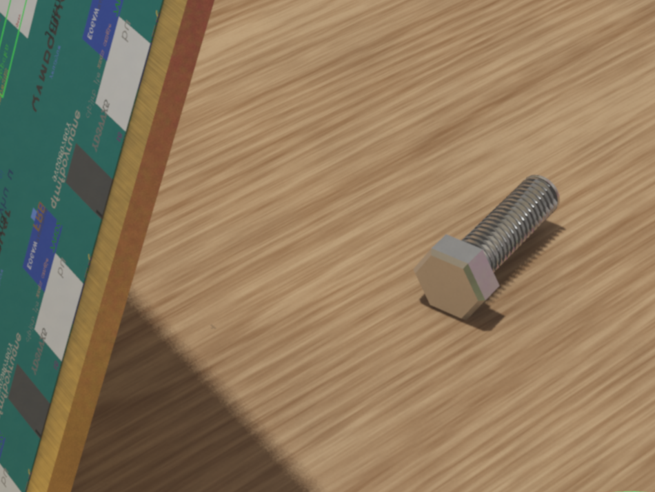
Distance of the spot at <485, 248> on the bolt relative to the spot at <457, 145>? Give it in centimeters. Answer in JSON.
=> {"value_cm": 8.8}
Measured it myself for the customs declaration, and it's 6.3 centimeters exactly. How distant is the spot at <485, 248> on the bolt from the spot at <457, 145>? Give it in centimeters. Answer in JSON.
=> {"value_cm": 6.3}
